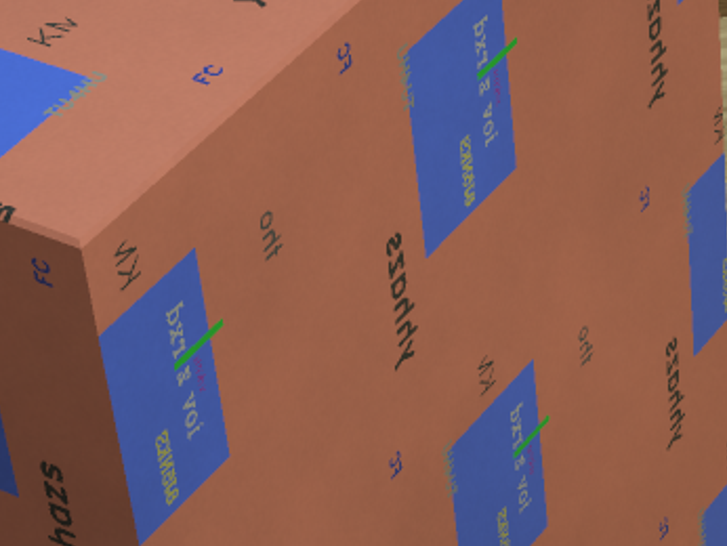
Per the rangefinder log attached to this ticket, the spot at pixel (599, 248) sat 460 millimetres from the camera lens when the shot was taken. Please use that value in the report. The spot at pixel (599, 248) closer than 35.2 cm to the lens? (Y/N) N
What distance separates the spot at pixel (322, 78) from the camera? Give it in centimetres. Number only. 38.4
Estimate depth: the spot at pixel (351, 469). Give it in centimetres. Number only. 41.7
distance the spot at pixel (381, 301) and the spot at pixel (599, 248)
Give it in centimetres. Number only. 5.9
